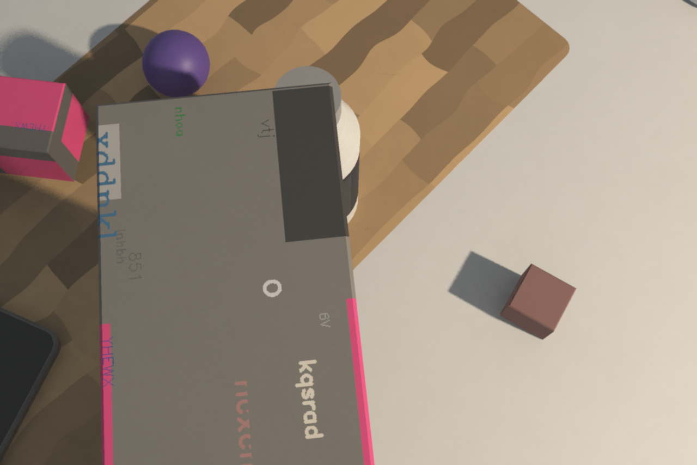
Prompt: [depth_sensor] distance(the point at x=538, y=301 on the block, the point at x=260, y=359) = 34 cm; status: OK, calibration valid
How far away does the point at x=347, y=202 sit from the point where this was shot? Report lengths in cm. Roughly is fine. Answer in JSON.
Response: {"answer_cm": 52}

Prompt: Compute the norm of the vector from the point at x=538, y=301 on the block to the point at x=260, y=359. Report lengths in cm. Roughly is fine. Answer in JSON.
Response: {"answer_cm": 34}

